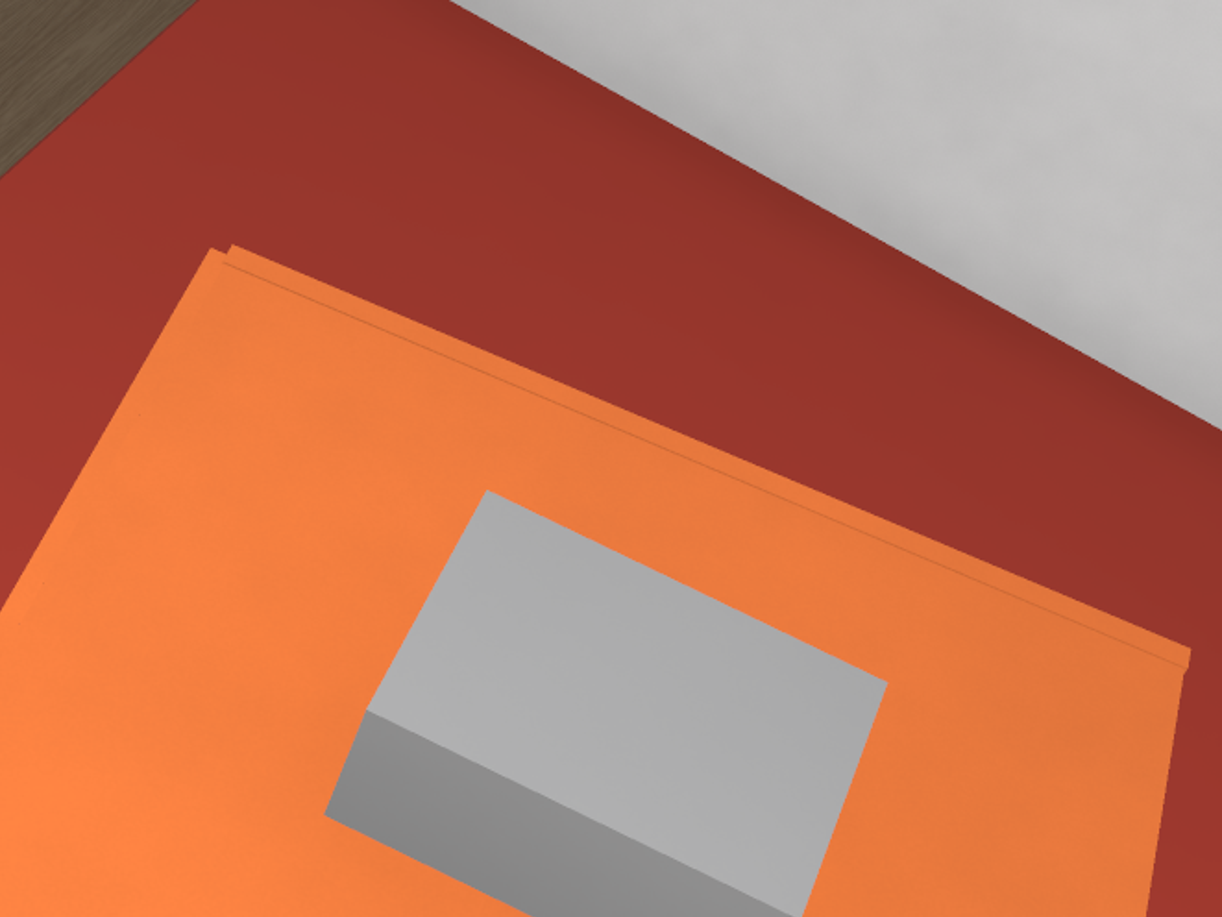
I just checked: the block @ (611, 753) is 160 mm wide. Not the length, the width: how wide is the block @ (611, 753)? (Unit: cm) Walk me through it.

Physical span ~ 16.0 cm (as stated)
Answer: 16.0 cm
